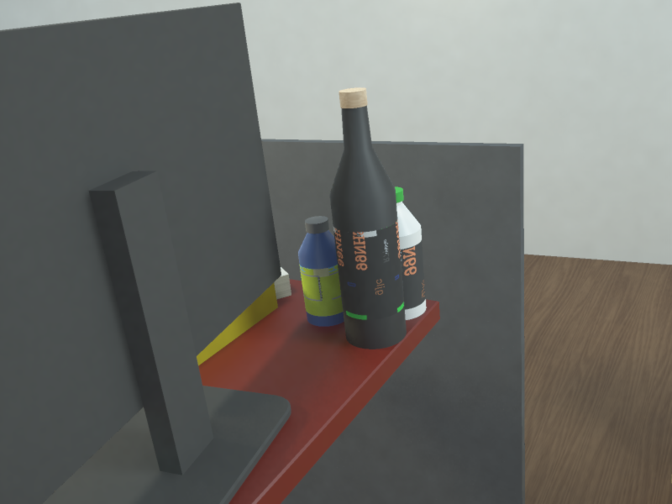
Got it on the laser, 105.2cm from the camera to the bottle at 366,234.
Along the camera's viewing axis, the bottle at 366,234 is 105.2cm out.
